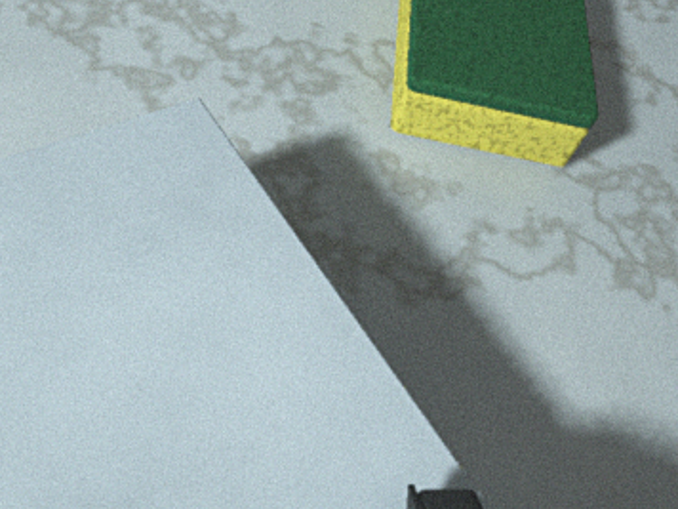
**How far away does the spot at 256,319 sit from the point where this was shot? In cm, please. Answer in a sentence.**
Its depth is about 17 centimetres.

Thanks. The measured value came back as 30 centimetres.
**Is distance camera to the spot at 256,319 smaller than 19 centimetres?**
No

